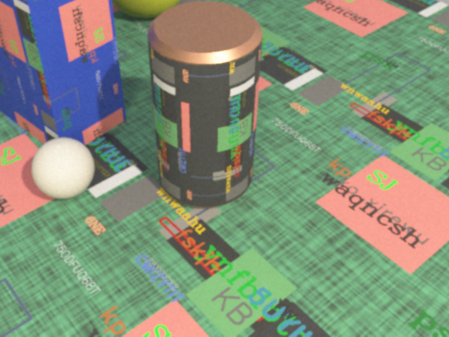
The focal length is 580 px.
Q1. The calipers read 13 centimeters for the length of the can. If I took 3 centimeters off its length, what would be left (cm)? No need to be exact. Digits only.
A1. 10

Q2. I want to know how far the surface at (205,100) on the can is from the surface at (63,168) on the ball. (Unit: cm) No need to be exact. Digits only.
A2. 11

